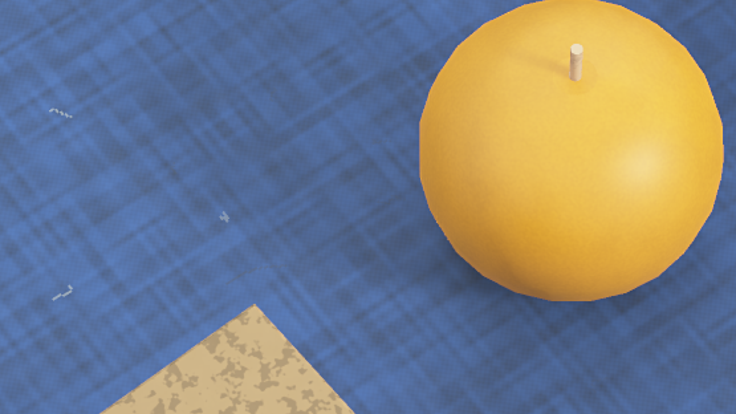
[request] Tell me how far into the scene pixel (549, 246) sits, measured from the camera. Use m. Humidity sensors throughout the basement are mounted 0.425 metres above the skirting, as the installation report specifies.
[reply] 0.812 metres
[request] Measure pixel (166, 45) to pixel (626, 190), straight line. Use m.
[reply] 0.126 metres
